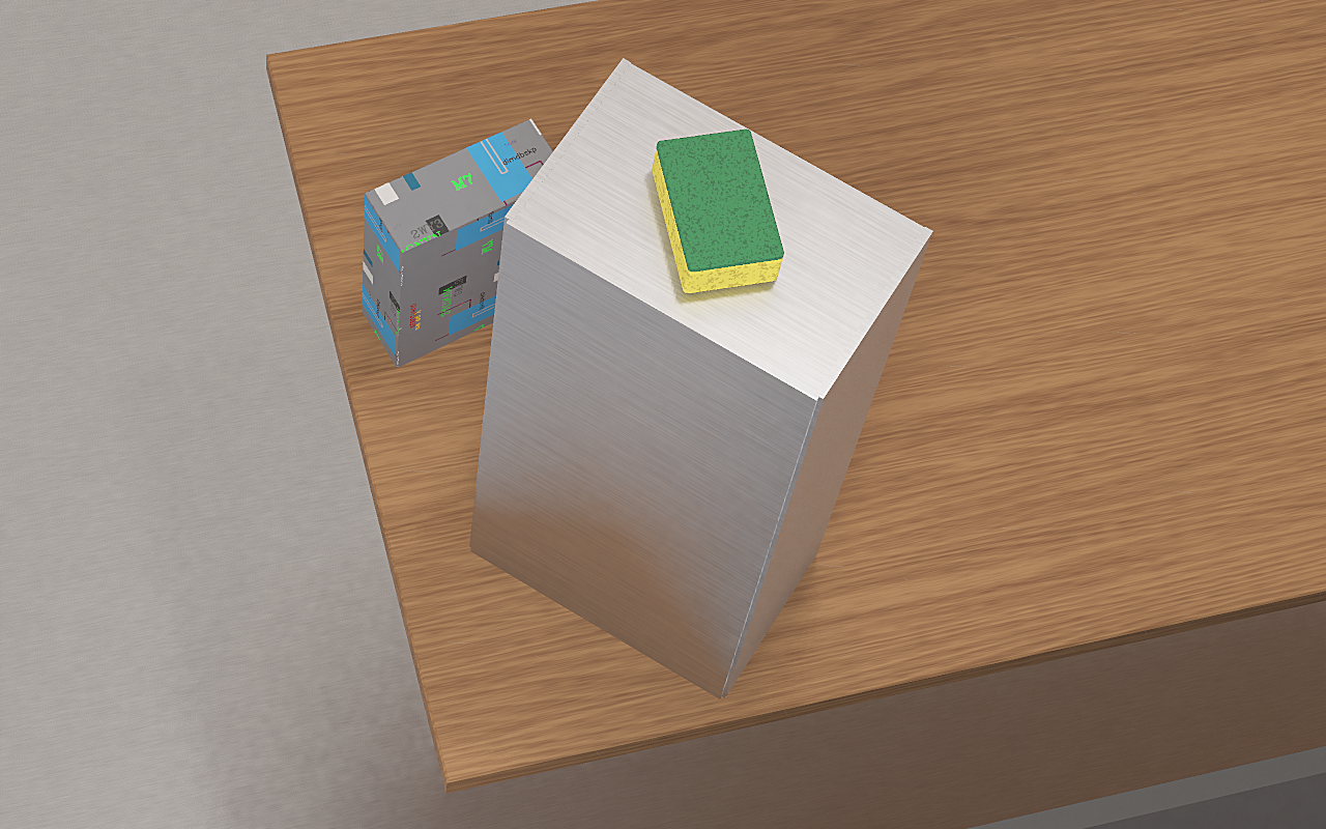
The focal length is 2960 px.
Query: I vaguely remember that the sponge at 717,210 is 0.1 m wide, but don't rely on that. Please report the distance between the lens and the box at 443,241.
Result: Roughly 2.53 m
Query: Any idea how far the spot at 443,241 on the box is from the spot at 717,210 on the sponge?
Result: Roughly 0.49 m
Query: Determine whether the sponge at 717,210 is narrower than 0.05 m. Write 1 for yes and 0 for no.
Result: 0
